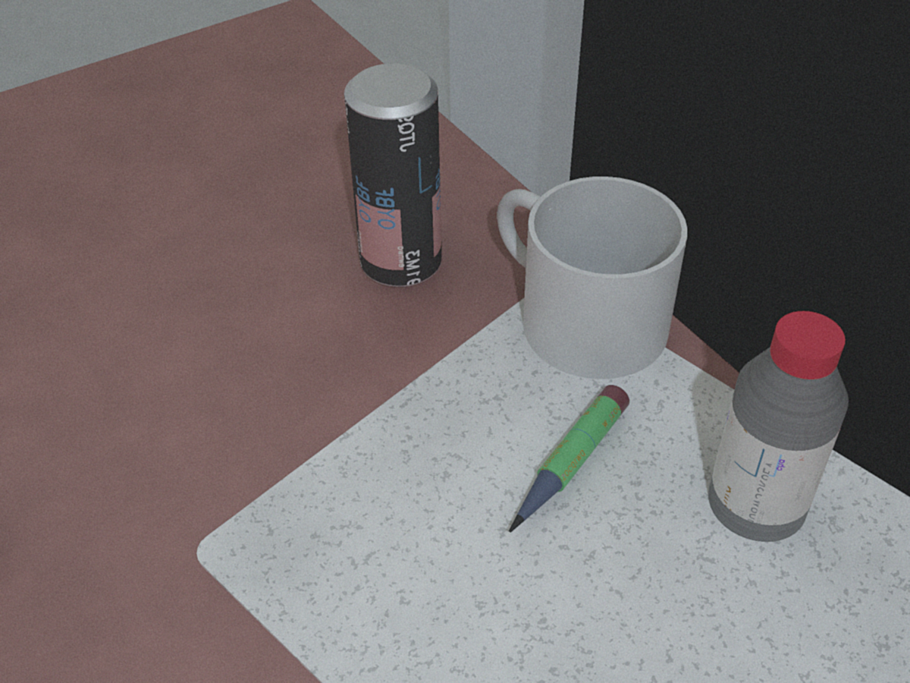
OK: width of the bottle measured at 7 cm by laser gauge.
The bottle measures 7 cm across.
